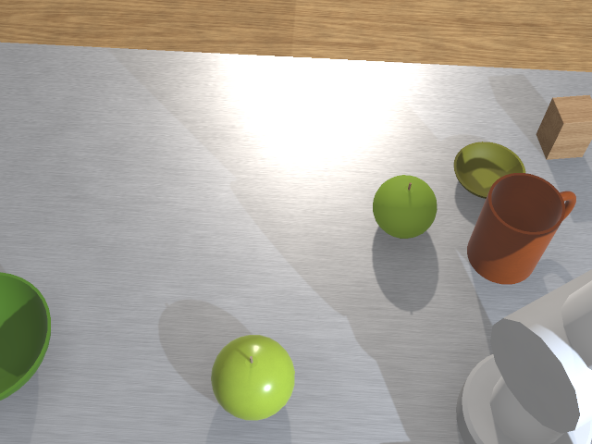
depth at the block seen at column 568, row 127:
78.8 cm.
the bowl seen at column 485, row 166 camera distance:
82.4 cm.
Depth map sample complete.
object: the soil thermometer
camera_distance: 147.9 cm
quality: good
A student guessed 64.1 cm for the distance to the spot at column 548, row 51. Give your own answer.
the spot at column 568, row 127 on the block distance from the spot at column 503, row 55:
142.4 cm.
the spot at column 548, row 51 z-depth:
212.8 cm.
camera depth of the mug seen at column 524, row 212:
74.1 cm.
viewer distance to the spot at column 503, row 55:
211.4 cm.
